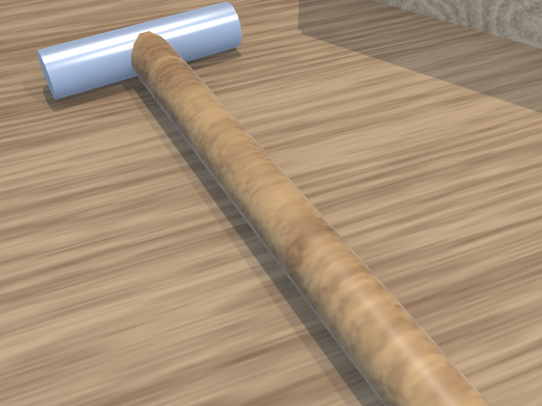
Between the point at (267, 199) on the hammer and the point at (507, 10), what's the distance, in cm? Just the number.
22.2
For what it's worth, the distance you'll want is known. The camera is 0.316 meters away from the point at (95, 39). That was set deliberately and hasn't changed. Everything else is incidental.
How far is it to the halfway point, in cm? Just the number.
15.8
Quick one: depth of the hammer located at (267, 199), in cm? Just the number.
23
